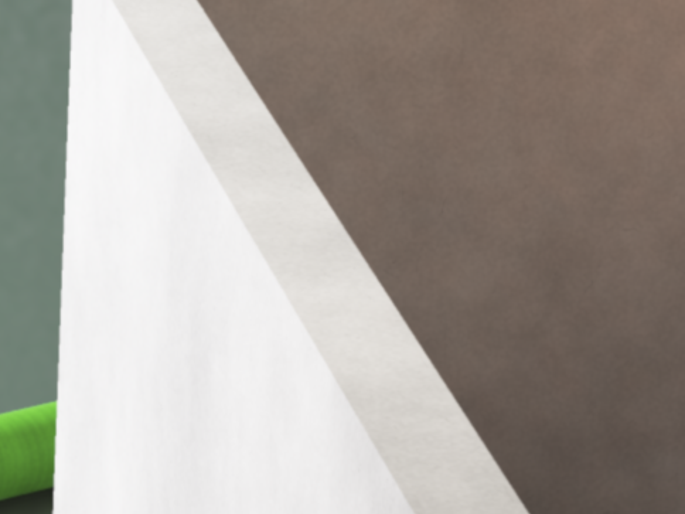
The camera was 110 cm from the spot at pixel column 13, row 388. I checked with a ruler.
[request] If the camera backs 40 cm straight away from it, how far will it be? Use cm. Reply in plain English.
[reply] That comes to 150 cm.
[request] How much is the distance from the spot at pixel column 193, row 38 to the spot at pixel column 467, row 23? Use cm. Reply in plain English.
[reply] Straight line: 7.8 cm.
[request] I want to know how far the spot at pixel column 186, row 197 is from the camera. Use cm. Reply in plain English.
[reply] The camera is 83.3 cm from the spot at pixel column 186, row 197.
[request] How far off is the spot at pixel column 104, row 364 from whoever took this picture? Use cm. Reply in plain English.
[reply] The depth is 91.4 cm.
